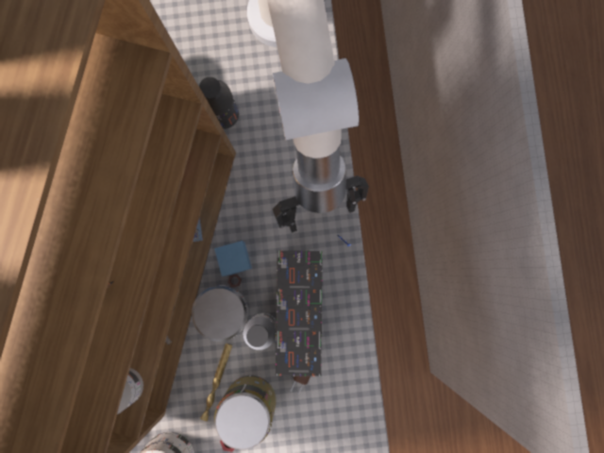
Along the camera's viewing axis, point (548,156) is 198.6 centimetres out.
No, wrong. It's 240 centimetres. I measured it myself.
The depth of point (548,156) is 240 centimetres.
